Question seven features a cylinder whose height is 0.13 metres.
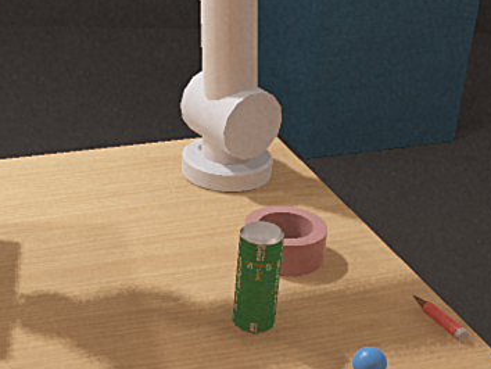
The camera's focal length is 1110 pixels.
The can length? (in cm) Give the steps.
Depth ≈ 134.9 cm
Opposite edges: (253, 332), (262, 222)
Span in pixels = sqrt((262 - 253)^2 + (332 - 222)^2) = 110 px
True span = depth * span in pixels / focal length = 134.9 * 110 / 1110 = 13.4 cm
